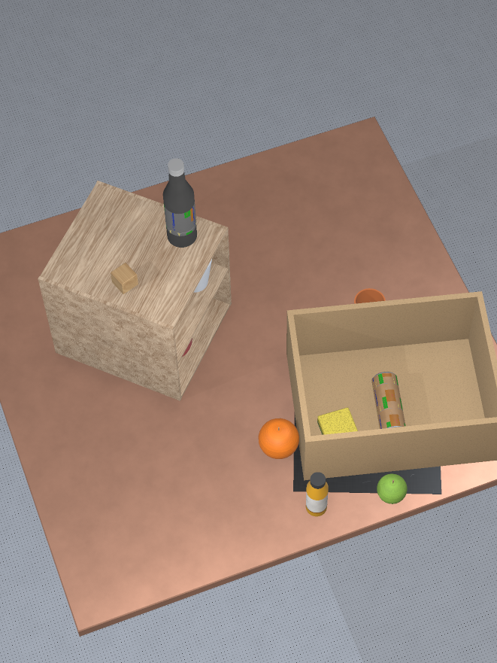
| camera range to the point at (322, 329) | 3.19 m. |
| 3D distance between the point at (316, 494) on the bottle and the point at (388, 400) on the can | 0.28 m. |
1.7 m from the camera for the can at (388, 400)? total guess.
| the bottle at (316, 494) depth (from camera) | 3.01 m. |
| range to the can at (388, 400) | 3.15 m. |
